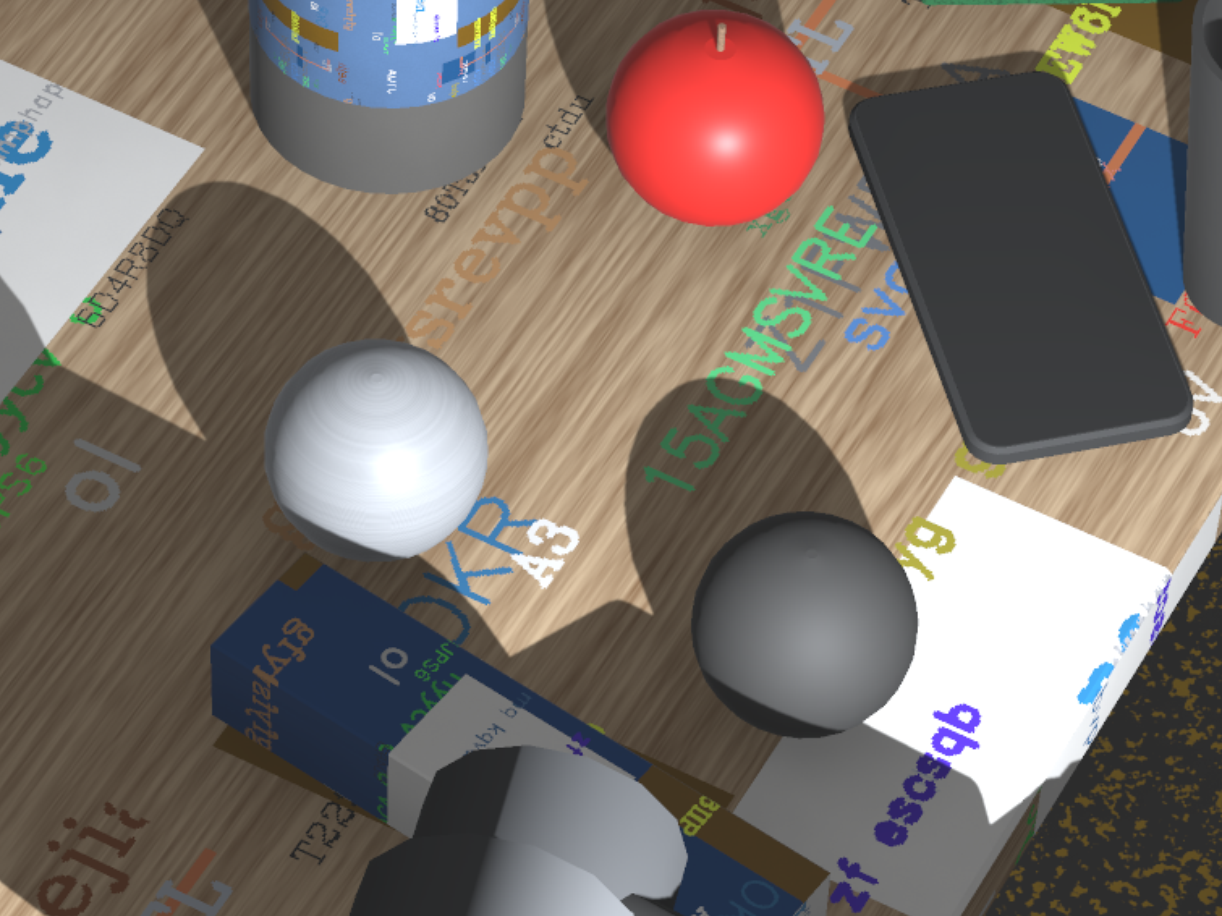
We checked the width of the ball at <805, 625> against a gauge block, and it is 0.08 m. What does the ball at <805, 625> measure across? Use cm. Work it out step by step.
Physical size = 8.0 cm (your figure)
Answer: 8.0 cm
